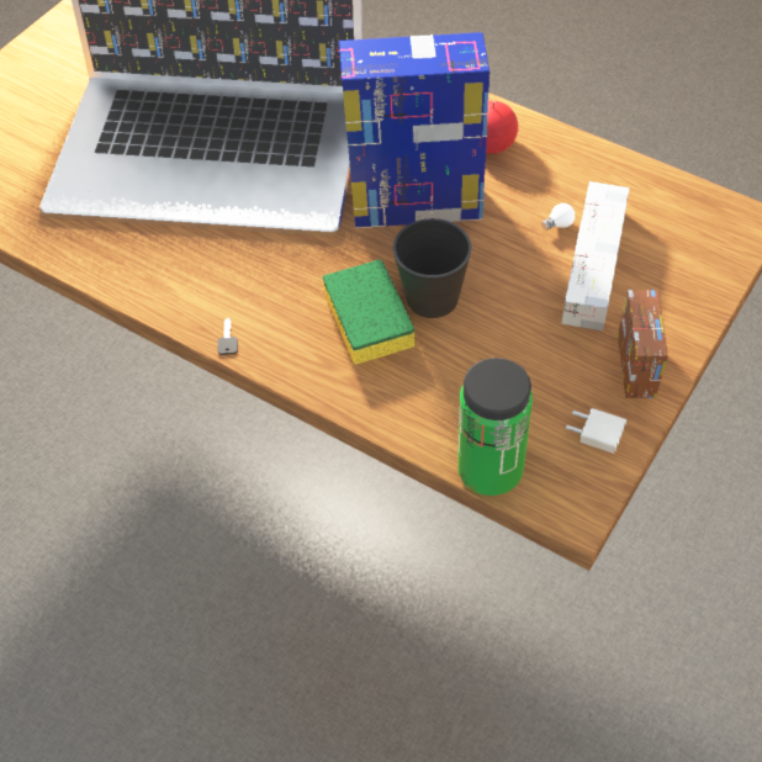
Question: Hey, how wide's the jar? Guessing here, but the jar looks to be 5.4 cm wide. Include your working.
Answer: Distance ≈ 97.0 cm
Endpoints: (458, 424), (527, 428)
Size in the image = √((527 - 458)² + (428 - 424)²) = 69 px
Focal length ≈ 1090 px
Real size = distance × size in the image / focal length = 97.0 × 69 / 1090 = 6.1 cm
